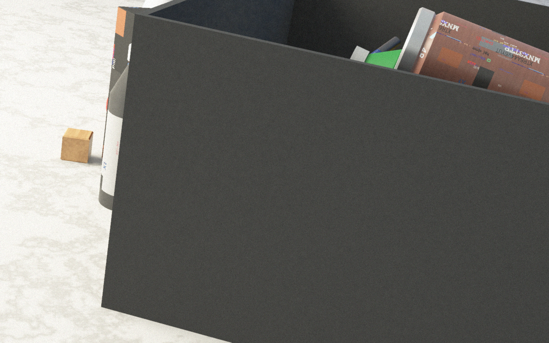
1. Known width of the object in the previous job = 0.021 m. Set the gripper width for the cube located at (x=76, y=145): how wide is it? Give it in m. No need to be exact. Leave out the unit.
0.03
